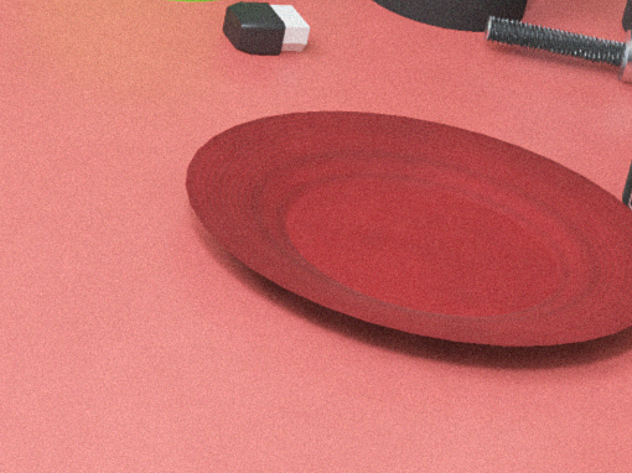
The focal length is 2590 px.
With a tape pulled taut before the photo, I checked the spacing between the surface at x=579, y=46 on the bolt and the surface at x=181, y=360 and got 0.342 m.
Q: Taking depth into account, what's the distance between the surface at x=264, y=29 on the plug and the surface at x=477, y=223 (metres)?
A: 0.154
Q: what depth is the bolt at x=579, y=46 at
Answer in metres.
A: 1.107
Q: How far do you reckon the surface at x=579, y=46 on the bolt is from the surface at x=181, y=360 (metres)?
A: 0.342
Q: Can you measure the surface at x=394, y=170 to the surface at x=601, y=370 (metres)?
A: 0.136
